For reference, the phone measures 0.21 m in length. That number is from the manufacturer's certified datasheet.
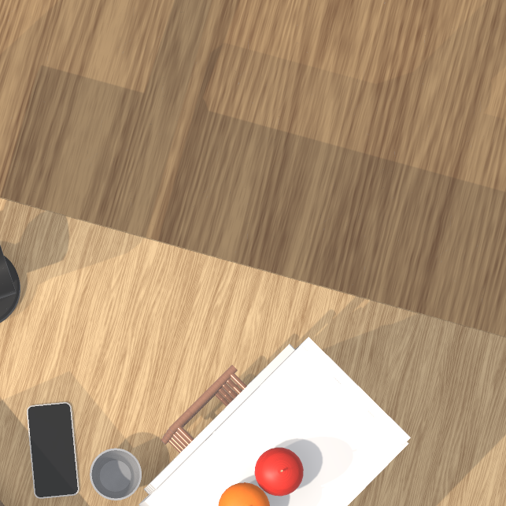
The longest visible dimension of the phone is 0.21 m.
